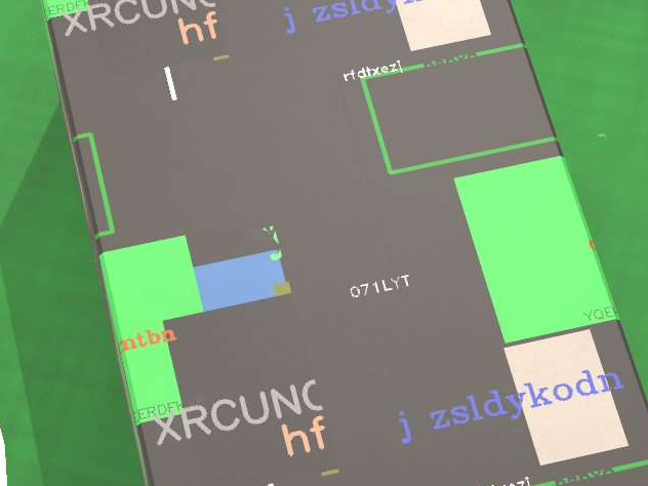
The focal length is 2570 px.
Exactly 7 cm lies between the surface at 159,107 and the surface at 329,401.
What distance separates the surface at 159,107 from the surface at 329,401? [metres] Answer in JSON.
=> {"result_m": 0.07}
